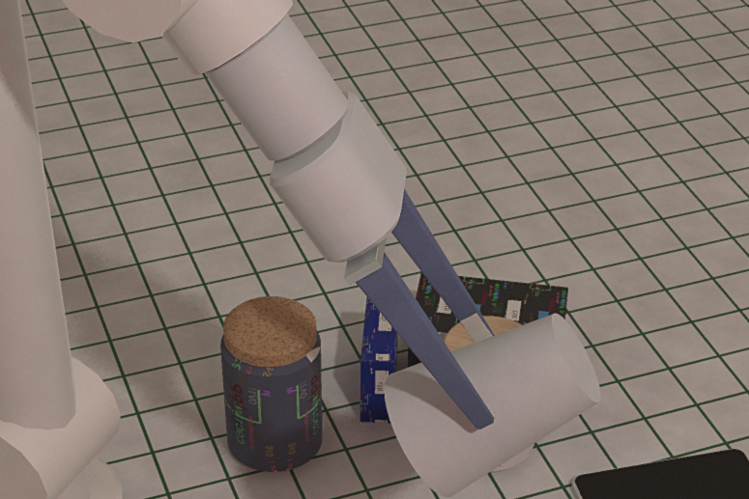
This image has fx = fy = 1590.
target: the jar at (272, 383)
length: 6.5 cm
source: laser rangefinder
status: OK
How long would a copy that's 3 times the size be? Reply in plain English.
It works out to 19.5 cm.
